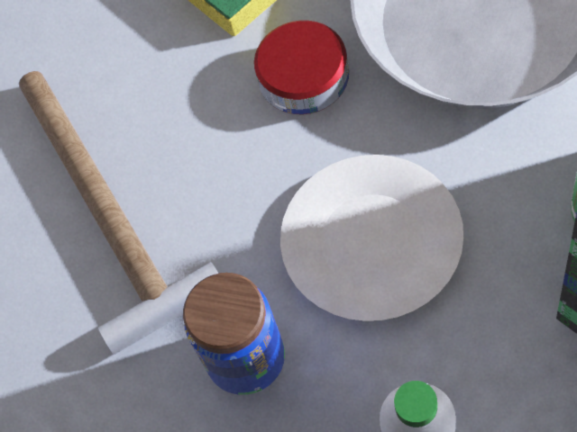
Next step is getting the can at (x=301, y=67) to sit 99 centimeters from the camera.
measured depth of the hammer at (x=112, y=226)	107 centimeters
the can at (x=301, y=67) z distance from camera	110.6 centimeters
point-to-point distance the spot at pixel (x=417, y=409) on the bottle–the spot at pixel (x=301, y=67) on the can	37.9 centimeters
